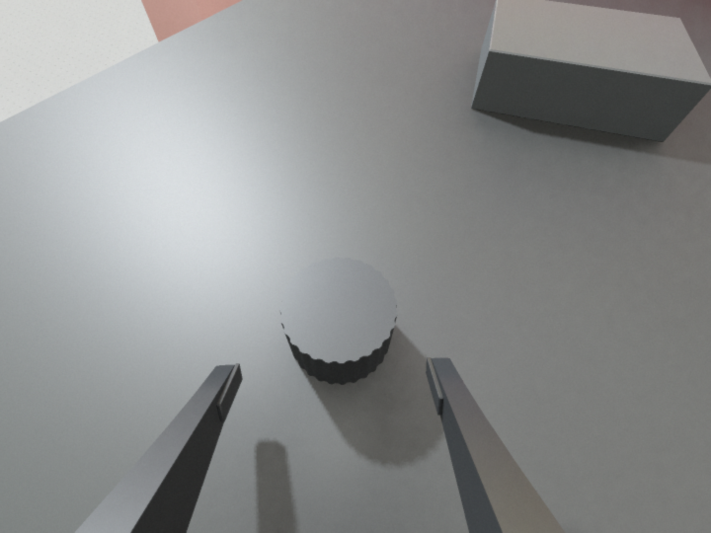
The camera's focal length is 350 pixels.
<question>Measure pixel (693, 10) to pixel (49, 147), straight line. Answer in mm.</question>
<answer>570</answer>
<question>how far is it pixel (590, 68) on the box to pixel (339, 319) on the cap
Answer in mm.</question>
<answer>217</answer>
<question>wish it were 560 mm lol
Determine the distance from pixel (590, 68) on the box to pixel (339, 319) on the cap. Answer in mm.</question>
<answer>217</answer>
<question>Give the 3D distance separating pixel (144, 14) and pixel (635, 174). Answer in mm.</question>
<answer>2789</answer>
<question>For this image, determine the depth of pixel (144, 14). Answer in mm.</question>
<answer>2114</answer>
